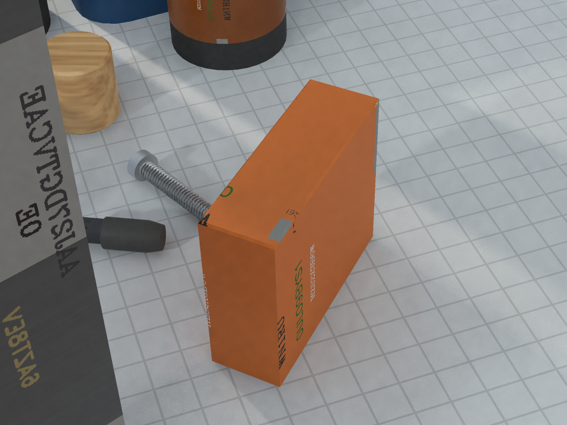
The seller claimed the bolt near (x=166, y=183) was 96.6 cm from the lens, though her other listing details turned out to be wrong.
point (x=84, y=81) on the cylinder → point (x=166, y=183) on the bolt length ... 5.9 cm
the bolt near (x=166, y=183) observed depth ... 45.3 cm
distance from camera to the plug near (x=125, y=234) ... 42.9 cm
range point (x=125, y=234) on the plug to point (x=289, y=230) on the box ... 10.3 cm
